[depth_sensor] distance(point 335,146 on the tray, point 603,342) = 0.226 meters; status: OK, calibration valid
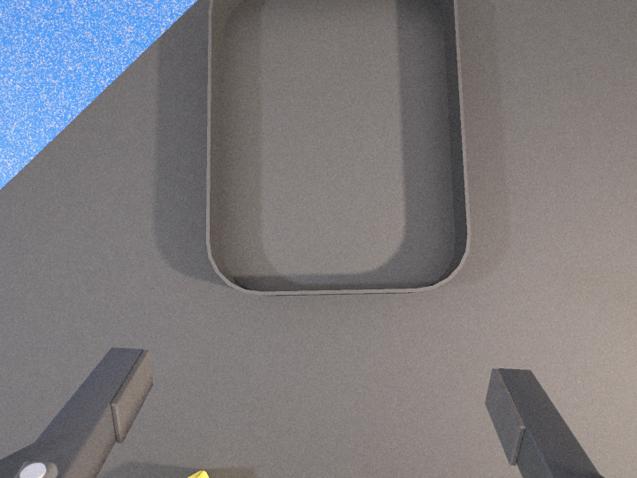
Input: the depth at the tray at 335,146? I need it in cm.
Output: 35.6cm
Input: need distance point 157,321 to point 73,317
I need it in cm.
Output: 6.1cm
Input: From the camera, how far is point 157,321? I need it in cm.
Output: 34.9cm
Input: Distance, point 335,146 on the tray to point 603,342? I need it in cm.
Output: 22.6cm
